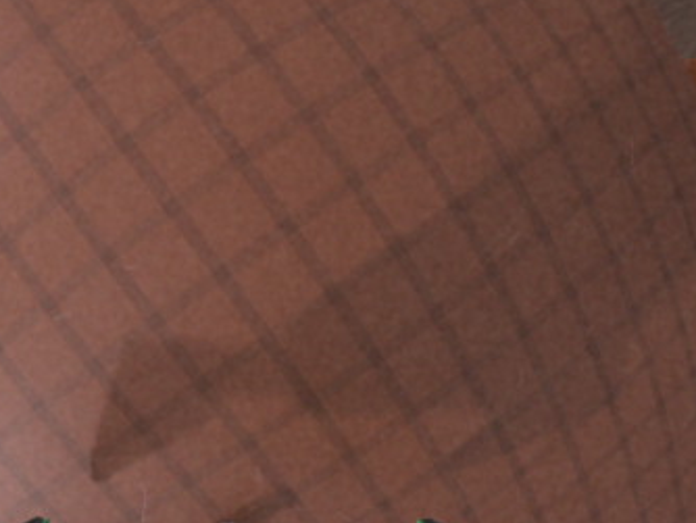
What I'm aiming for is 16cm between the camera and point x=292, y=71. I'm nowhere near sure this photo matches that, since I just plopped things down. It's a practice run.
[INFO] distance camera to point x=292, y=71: 13cm.
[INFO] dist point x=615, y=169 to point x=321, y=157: 10cm.
